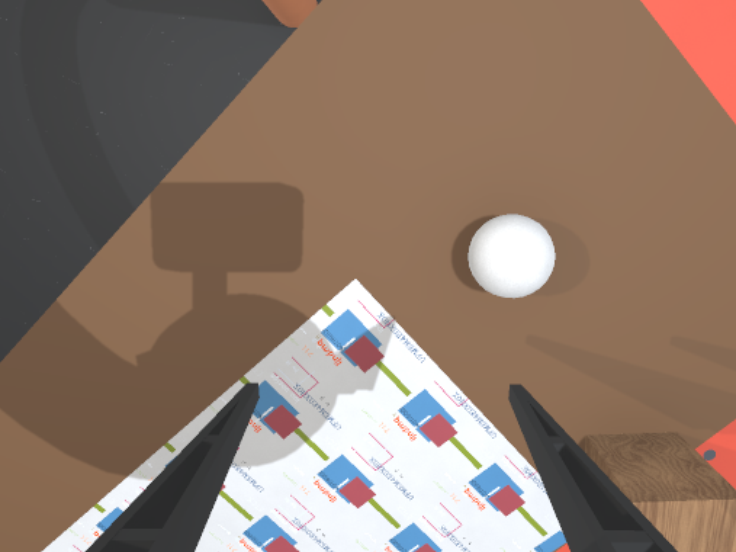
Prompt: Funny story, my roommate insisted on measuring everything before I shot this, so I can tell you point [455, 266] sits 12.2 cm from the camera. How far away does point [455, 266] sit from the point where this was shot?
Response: 12.2 cm.

